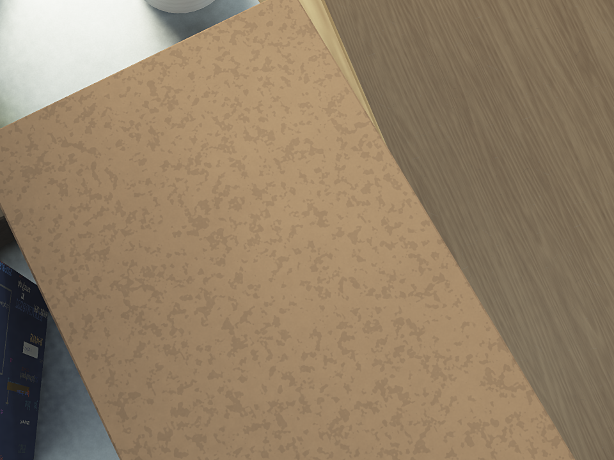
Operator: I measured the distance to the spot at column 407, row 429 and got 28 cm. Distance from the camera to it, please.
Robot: That's given as 28 cm.
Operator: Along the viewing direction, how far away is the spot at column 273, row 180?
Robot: It's 30 cm away.
